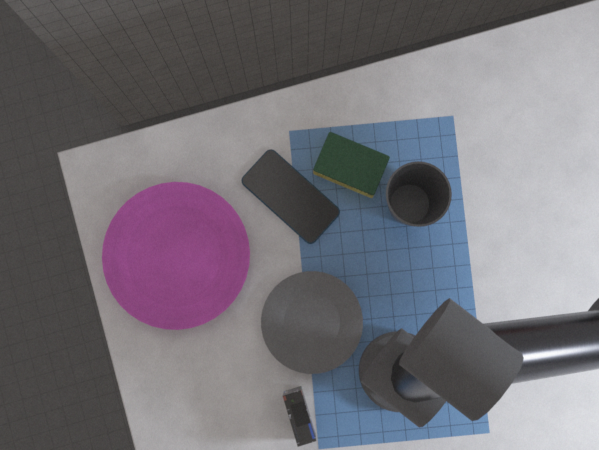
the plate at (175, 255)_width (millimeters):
215
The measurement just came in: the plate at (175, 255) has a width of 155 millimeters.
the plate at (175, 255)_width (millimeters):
155
